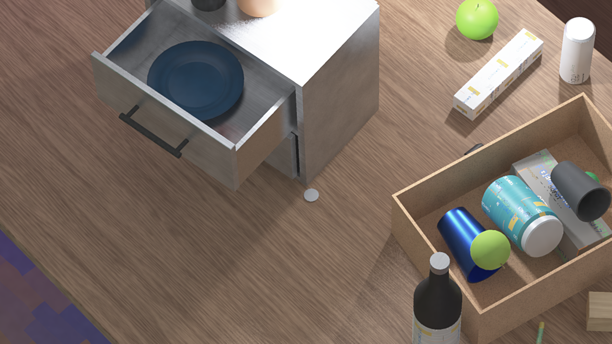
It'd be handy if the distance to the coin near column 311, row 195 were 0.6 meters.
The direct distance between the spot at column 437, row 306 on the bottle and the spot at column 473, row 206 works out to 0.37 meters.
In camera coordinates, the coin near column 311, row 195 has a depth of 3.83 meters.
